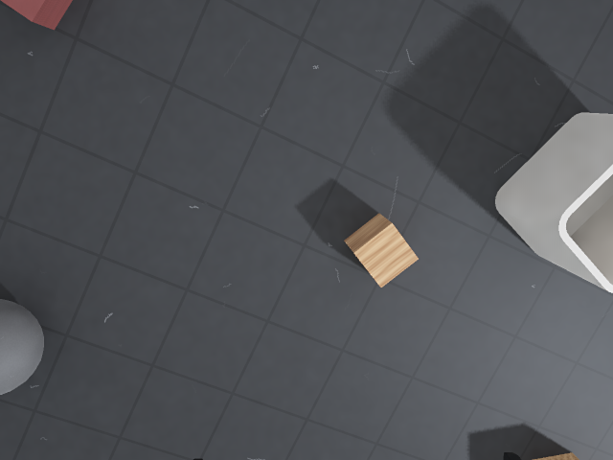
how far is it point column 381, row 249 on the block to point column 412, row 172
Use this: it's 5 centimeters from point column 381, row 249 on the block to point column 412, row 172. 5 centimeters
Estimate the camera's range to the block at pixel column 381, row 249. 29 centimeters
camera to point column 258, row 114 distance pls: 28 centimeters
